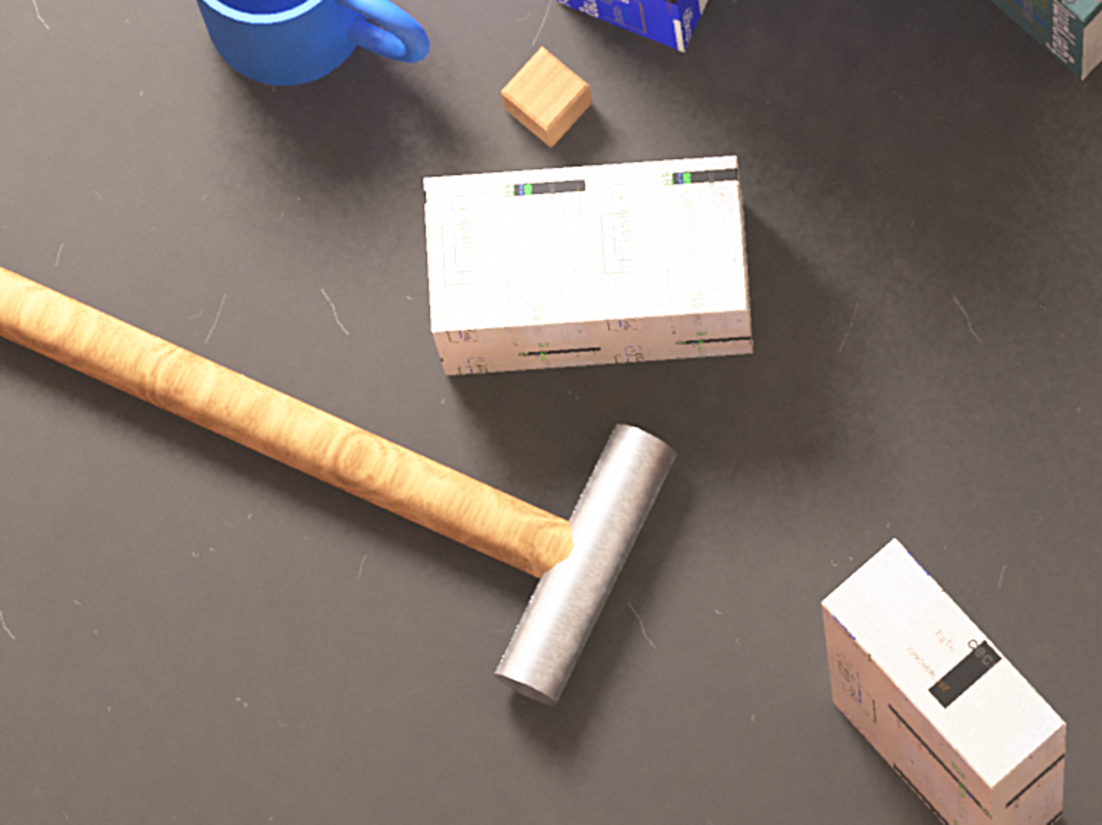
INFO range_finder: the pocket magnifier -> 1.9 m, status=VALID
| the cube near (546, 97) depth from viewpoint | 2.6 m |
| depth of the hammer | 2.6 m |
